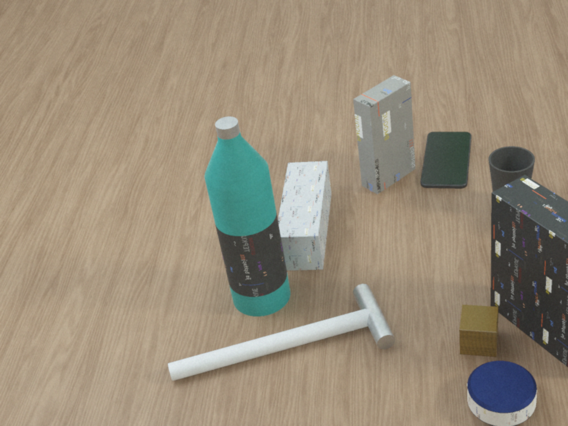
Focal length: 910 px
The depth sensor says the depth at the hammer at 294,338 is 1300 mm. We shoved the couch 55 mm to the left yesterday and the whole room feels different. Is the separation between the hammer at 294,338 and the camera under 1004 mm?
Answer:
nope
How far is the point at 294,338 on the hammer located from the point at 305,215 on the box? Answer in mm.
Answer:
Straight line: 225 mm.
